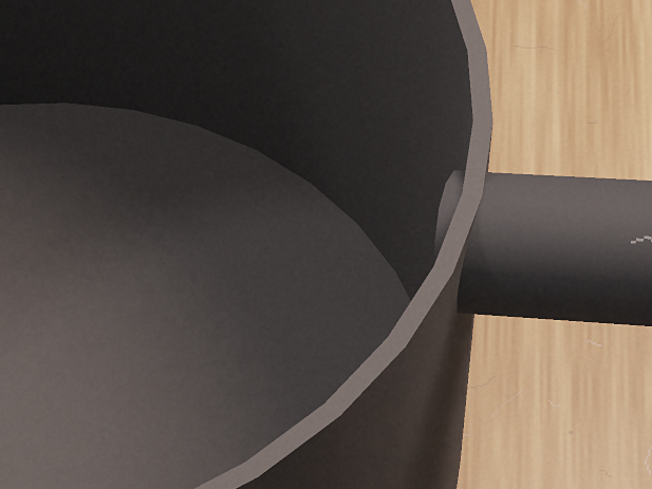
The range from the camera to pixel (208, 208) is 47.4cm.
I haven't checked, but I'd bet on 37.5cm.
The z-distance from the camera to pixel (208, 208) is 47.4cm.
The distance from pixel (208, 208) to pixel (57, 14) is 4.8cm.
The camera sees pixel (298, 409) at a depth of 44.4cm.
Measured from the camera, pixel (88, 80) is 48.5cm away.
